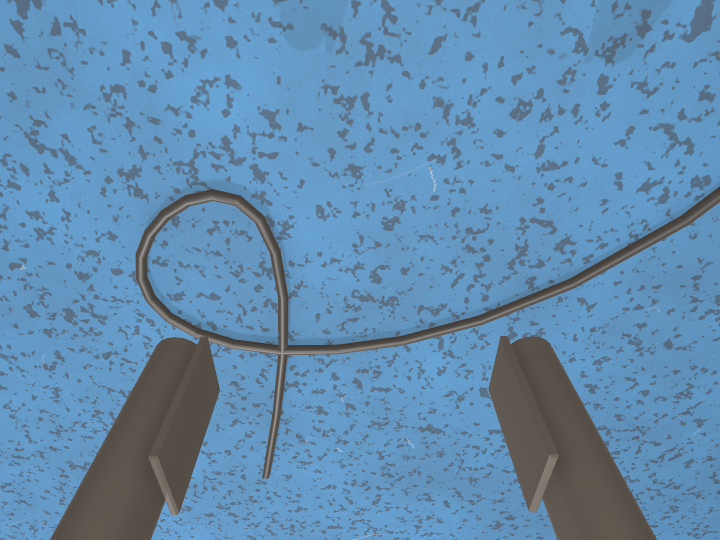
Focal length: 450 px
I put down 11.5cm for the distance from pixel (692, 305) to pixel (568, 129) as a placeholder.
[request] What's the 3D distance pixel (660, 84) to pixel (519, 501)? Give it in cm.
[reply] 24cm
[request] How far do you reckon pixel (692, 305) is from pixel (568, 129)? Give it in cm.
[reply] 10.3cm
